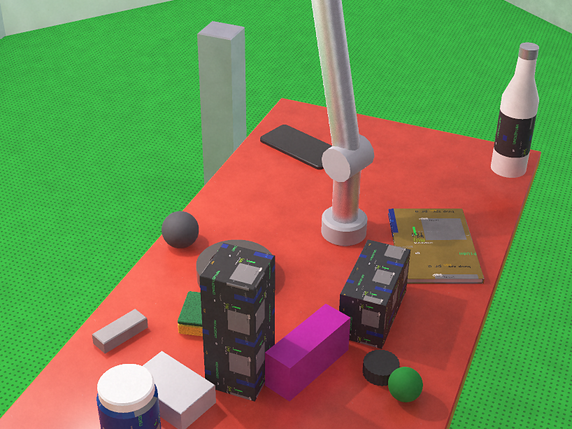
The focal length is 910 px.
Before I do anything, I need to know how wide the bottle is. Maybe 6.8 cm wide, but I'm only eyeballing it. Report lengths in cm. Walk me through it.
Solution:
Depth ≈ 148.5 cm
Opposite edges: (500, 106), (536, 112)
Span in the image = √((536 - 500)² + (112 - 106)²) = 36 px
Actual span = depth · span in the image / focal length = 148.5 · 36 / 910 = 5.9 cm
